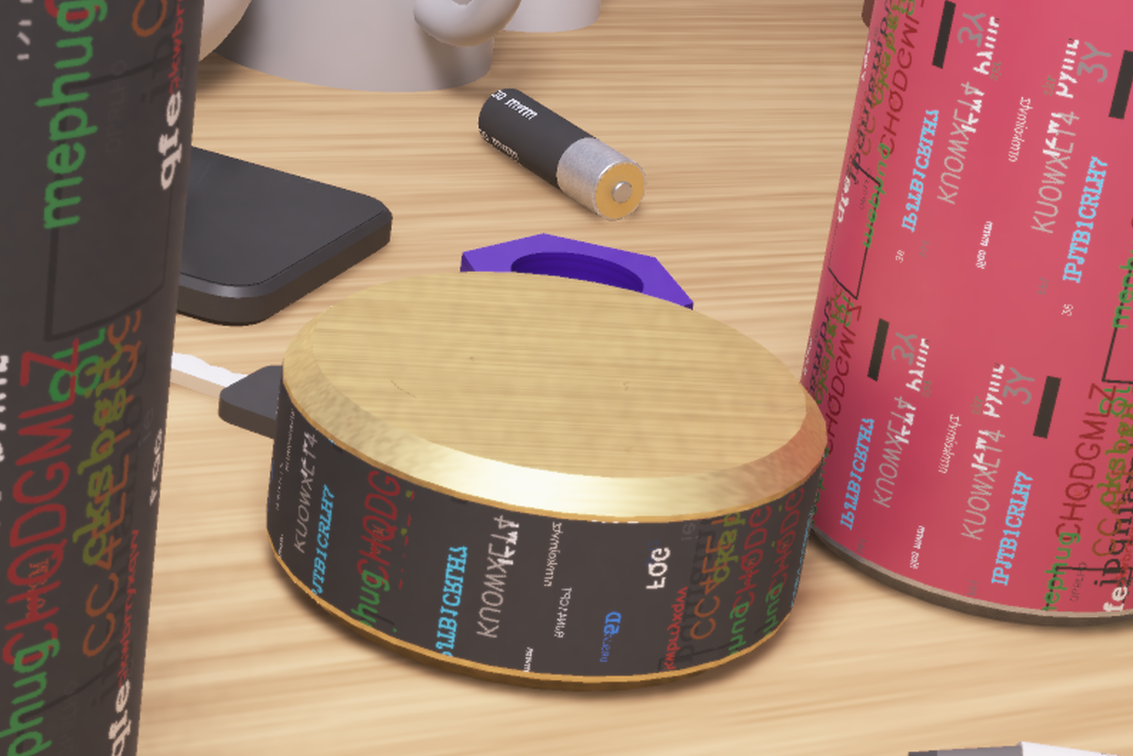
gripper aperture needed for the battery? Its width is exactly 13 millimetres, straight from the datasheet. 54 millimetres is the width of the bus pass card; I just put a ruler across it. 13 millimetres.
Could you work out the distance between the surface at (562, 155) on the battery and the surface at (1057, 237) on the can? ~190 millimetres.
